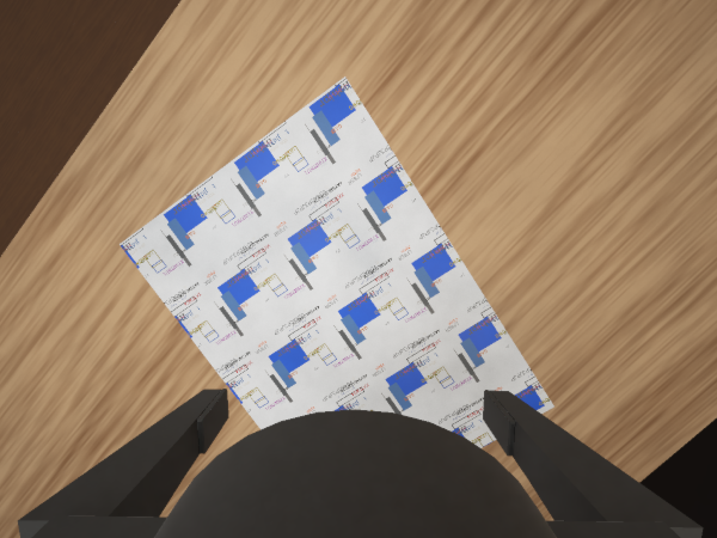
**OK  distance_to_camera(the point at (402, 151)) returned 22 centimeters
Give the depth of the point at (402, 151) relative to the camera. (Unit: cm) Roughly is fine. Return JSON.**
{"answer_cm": 22}

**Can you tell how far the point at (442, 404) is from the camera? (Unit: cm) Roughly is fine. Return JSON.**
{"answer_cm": 25}

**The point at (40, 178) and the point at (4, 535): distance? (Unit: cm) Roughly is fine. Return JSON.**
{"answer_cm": 130}

